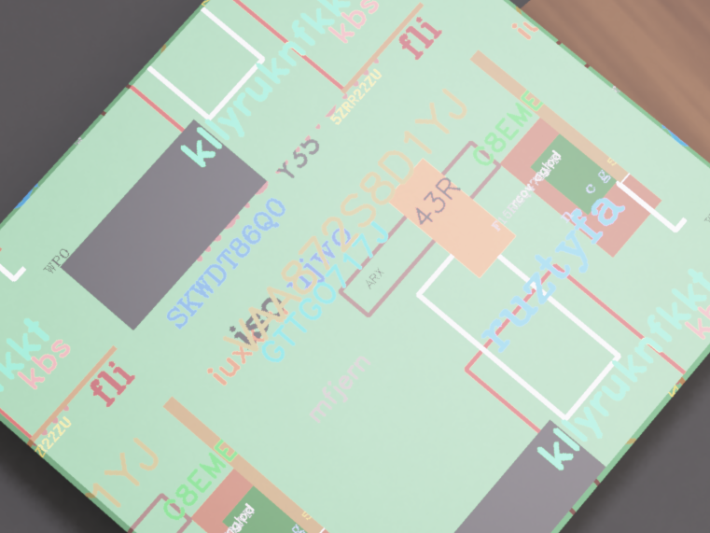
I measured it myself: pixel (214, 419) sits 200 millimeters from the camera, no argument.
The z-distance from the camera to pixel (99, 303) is 202 millimeters.
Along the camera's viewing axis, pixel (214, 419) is 200 millimeters out.
